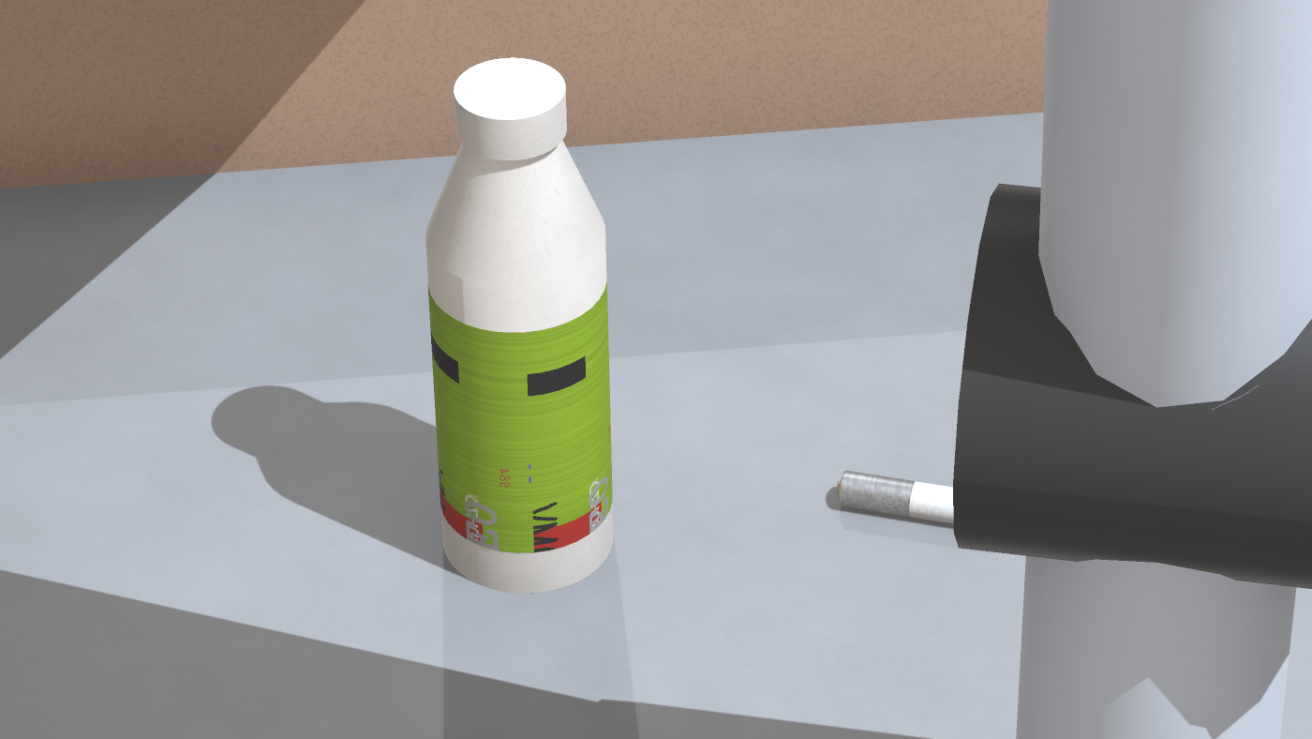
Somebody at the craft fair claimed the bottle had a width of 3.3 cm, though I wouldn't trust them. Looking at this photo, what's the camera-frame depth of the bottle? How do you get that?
Actual size ≈ 4.9 cm
Opposite edges: (430, 329), (608, 321)
Size in the image = √((608 - 430)² + (329 - 321)²) = 178 px
Focal length ≈ 4130 px
Depth = focal length × actual size / size in the image = 4130 × 4.9 / 178 = 113.7 cm
